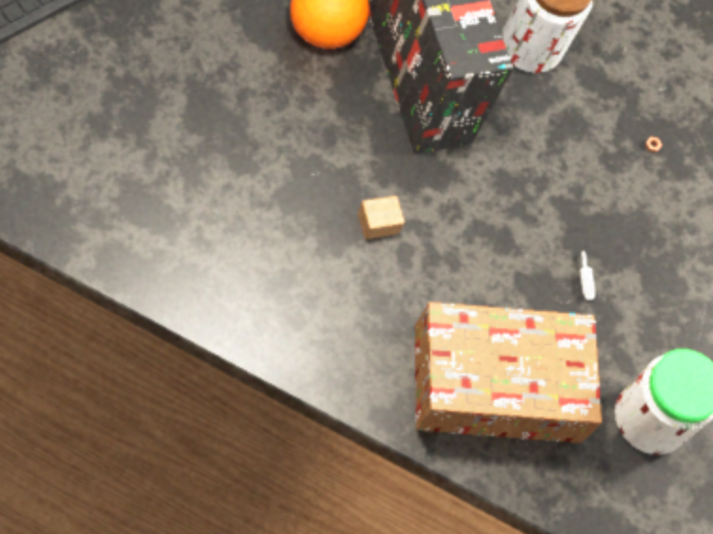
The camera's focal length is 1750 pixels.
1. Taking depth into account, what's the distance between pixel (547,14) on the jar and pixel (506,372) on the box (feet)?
1.2 feet
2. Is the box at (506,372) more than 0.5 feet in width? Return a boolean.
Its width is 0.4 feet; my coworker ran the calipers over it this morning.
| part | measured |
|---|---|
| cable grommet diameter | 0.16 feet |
false
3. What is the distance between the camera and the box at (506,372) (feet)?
5.5 feet
